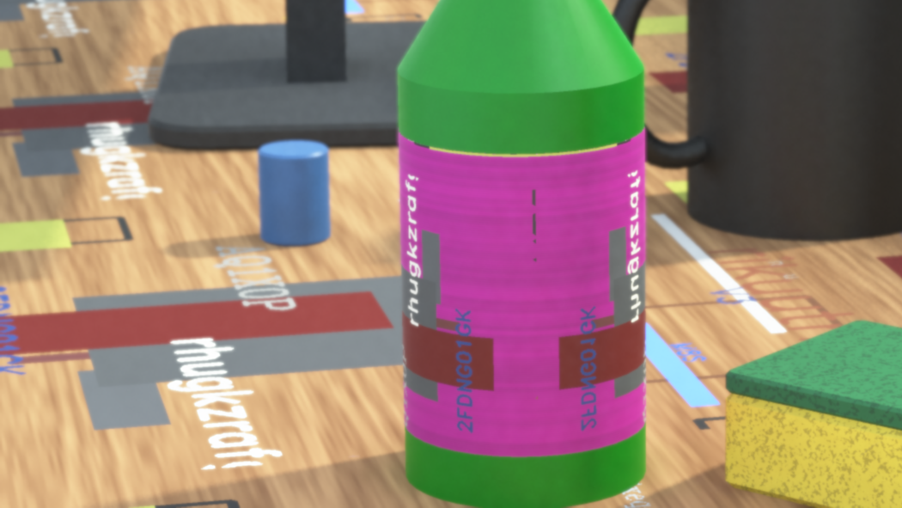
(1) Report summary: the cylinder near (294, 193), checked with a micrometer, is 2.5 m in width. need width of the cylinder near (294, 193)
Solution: It looks closer to 2.5cm, so I'd double-check that 2.5 m.
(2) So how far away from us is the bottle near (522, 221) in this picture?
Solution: About 88.3cm from the camera.
